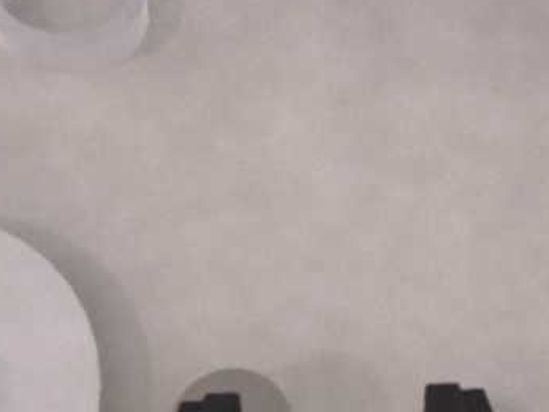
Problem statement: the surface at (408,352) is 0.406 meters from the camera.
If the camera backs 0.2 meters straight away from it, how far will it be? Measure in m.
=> 0.606 meters
